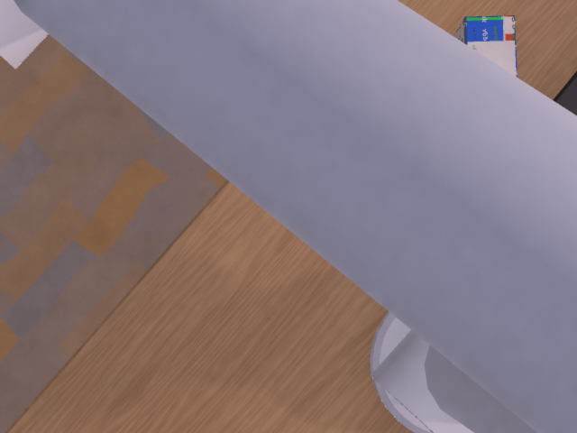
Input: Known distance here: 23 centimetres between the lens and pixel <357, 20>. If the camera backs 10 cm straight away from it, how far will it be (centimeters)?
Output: 33 cm
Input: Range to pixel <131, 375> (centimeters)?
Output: 69.3 cm
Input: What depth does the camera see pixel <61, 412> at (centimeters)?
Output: 69.1 cm
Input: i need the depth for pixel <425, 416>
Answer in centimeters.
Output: 57.6 cm
